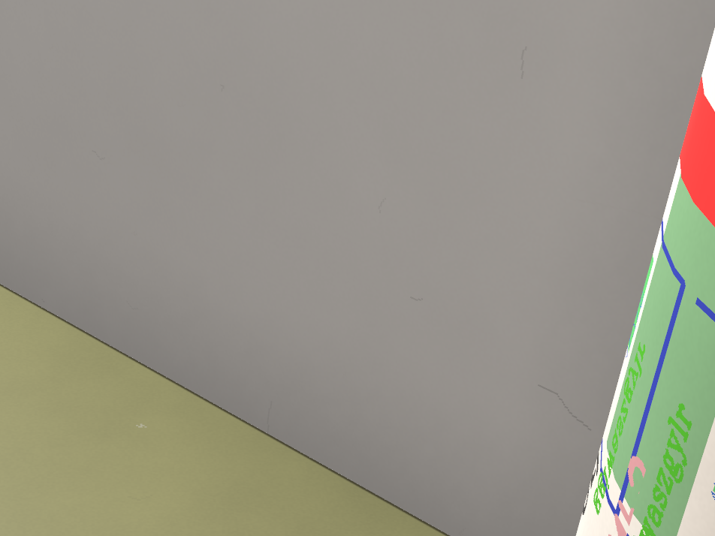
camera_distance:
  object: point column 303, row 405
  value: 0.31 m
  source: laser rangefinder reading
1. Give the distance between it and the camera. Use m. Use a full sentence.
The distance between the lens and point column 303, row 405 is 0.31 m.
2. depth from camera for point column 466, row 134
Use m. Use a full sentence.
Seen from the camera, point column 466, row 134 lies at a depth of 0.259 m.
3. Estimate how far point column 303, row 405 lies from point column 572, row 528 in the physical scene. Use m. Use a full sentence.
The Euclidean distance from point column 572, row 528 to point column 303, row 405 measures 0.071 m.
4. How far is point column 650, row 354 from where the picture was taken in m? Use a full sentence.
Along the camera's viewing axis, point column 650, row 354 is 0.18 m out.
